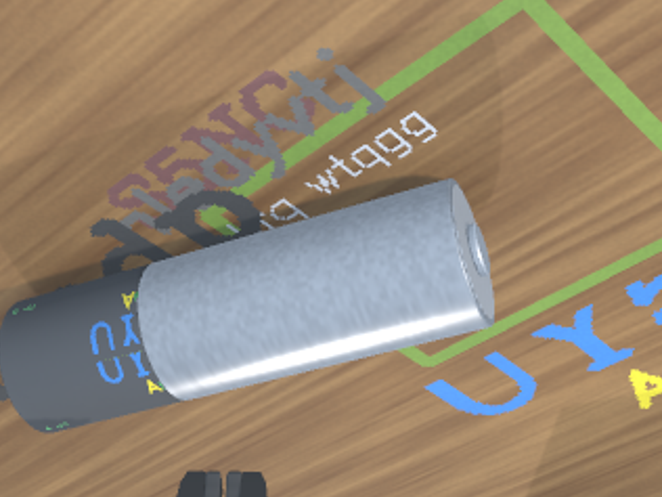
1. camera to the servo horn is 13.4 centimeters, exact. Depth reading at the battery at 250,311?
14.6 centimeters
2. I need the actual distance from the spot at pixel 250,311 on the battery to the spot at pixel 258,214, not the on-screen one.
1.8 centimeters
